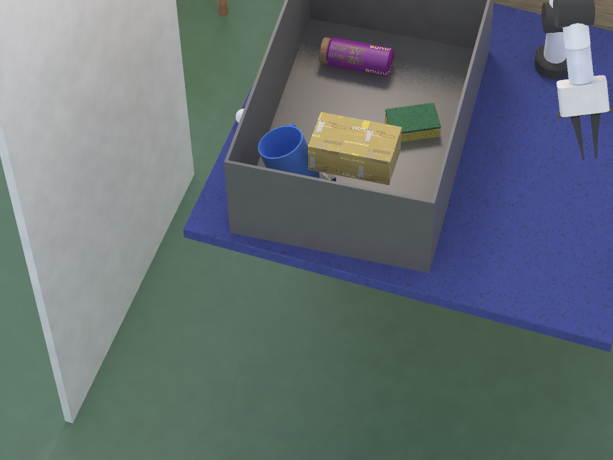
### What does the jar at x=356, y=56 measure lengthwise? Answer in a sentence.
The longest visible dimension of the jar at x=356, y=56 is 15 cm.

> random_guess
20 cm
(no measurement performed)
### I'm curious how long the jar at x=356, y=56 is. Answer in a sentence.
Along its longest axis, the jar at x=356, y=56 measures 15 cm.

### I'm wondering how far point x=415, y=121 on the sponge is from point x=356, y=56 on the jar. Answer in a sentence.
A straight line from point x=356, y=56 on the jar to point x=415, y=121 on the sponge would be 20 cm long.

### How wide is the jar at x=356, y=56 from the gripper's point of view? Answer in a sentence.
Measured across, the jar at x=356, y=56 comes to 6 cm.

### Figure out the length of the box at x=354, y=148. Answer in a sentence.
The true length of the box at x=354, y=148, not its pixel size, is 17 cm.

